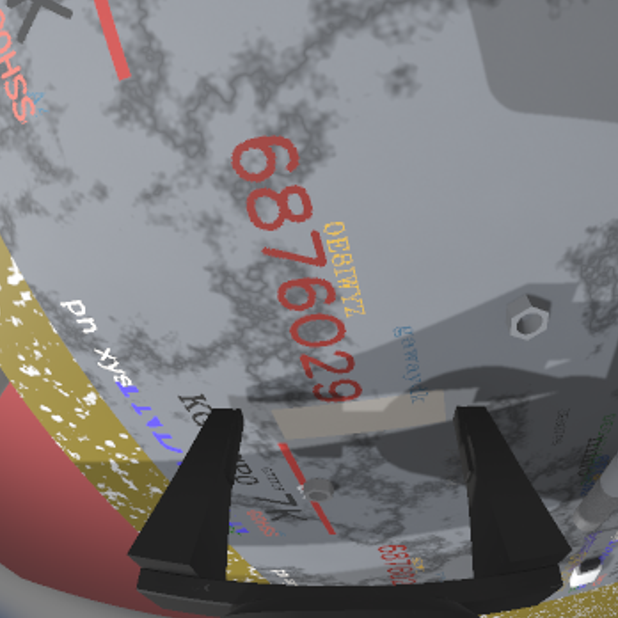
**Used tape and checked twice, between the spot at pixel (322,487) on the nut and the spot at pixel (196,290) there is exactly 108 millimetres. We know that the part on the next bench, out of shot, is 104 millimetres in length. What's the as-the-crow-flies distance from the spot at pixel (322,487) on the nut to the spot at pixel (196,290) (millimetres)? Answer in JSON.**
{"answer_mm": 108}

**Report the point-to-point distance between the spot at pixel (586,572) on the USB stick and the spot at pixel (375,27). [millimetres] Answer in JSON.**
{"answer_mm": 385}

